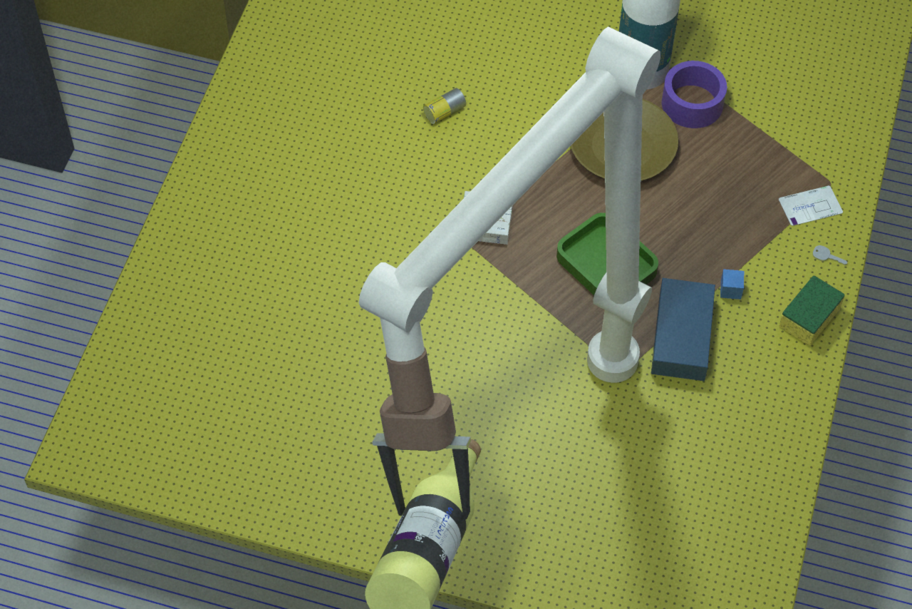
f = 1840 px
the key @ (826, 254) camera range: 2.78 metres
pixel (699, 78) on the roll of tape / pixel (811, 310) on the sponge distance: 0.47 metres
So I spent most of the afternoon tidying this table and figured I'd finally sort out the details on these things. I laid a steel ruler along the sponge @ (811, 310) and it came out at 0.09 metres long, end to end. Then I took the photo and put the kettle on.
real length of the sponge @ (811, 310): 0.09 metres
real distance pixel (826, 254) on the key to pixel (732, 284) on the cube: 0.16 metres
